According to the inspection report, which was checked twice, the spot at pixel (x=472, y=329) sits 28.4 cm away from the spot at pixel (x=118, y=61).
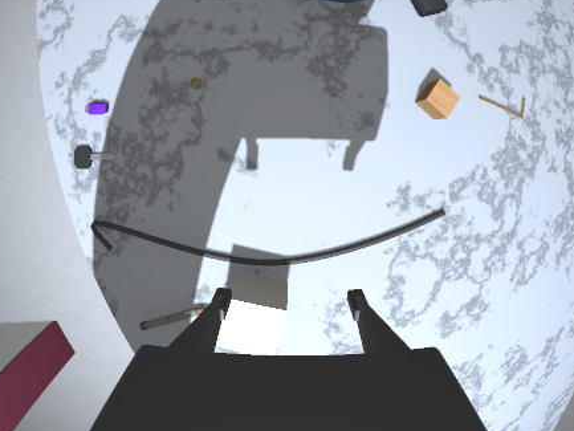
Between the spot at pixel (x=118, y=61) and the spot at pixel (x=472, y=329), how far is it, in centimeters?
28.4 cm.

